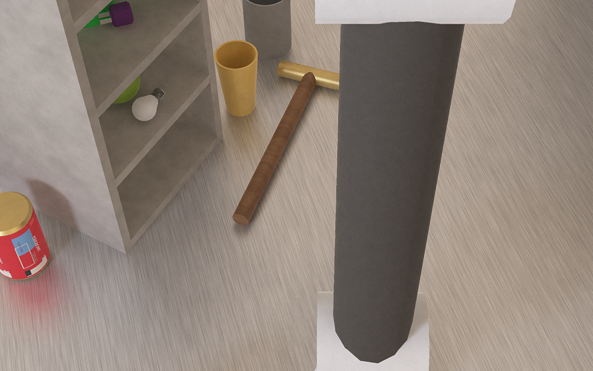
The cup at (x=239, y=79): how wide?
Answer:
56 mm
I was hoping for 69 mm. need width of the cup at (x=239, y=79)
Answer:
56 mm
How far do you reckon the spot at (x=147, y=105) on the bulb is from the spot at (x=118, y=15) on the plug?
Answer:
133 mm
